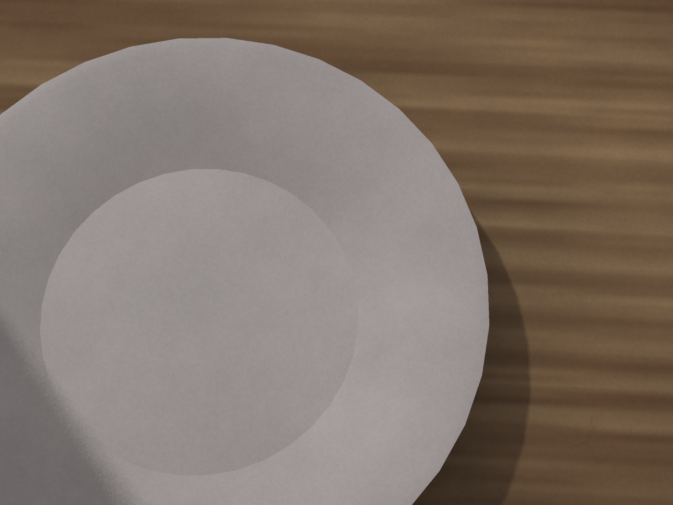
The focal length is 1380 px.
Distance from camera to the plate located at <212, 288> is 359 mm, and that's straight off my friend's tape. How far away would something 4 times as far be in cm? 143.6cm.
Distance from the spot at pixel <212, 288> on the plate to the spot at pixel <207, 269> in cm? About 0.5cm.
